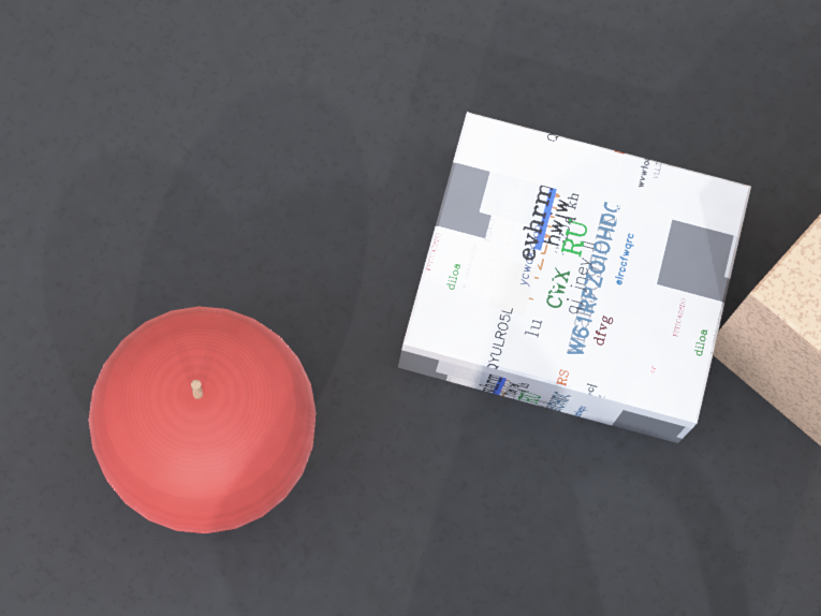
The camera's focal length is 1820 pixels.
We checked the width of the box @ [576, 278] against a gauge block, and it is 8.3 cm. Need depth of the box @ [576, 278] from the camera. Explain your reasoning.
Real span ≈ 8.3 cm (given)
Edge pixels: (432, 240), (721, 316)
Apparent span = √((721 − 432)² + (316 − 240)²) = 299 px
Distance from the camera = focal length × real span / apparent span = 1820 × 8.3 / 299 = 50.5 cm
